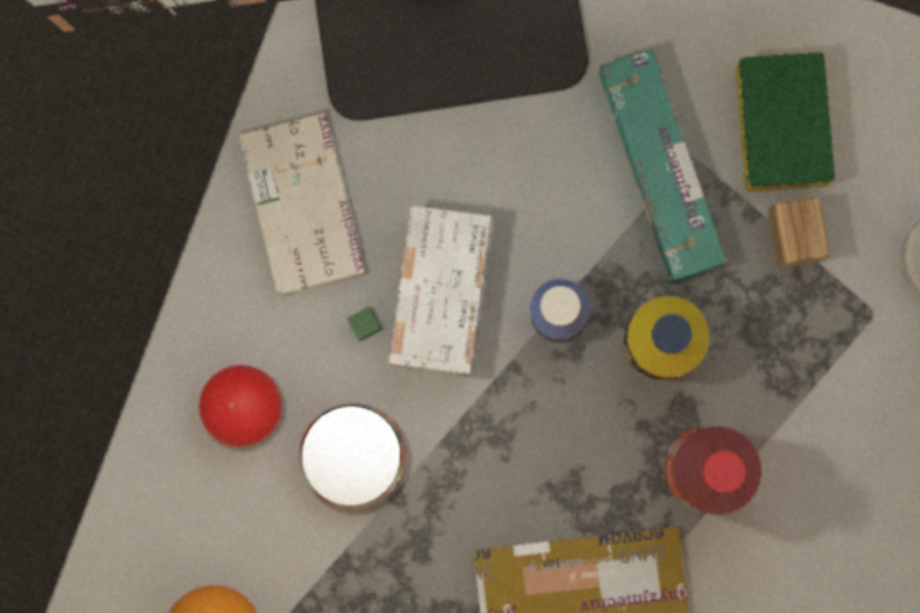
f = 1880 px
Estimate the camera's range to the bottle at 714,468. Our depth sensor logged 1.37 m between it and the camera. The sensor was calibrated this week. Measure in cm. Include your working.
Depth ≈ 137.0 cm, as given
So the depth is 137.0 cm.
